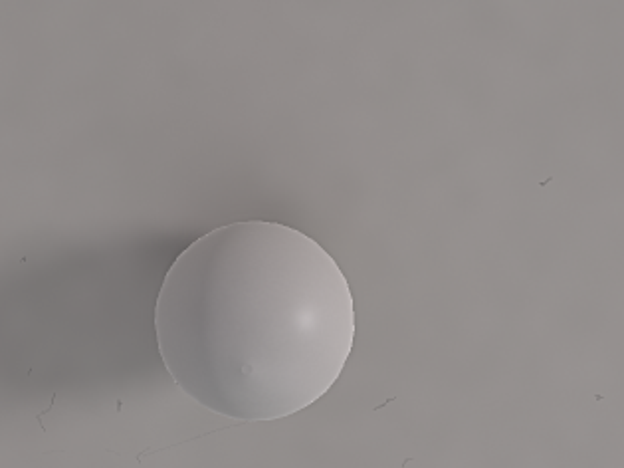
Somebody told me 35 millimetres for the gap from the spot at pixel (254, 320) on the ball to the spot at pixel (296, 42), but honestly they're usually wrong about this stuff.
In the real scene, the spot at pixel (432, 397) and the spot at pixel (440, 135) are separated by 66 millimetres, point to point.
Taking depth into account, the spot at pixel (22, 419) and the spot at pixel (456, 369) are 112 millimetres apart.
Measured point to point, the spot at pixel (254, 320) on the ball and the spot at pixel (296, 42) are 62 millimetres apart.
